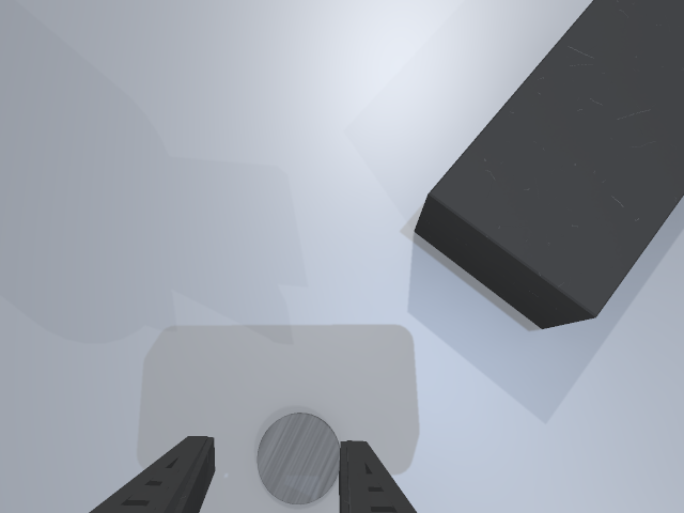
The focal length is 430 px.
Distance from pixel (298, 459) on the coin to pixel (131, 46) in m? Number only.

0.154

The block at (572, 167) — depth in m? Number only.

0.104

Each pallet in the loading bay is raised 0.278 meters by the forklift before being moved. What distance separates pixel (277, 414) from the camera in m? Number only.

0.122

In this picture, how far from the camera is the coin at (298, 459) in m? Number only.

0.117

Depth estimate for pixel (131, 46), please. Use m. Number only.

0.157

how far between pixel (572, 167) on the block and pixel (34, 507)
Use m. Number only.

0.17

